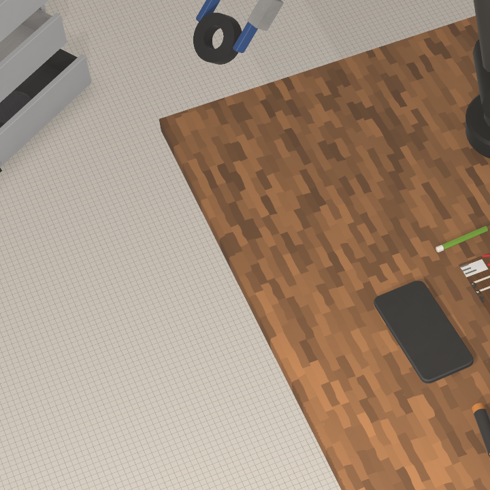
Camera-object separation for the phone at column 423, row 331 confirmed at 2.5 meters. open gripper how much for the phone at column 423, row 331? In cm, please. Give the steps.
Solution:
Distance ~ 250.0 cm, as given
Endpoints: (400, 346), (445, 317)
Apparent span = sqrt((445 - 400)**2 + (346 - 317)**2) = 54 px
Focal length ~ 1780 px
True span = distance * apparent span / focal length = 250.0 * 54 / 1780 = 7.6 cm
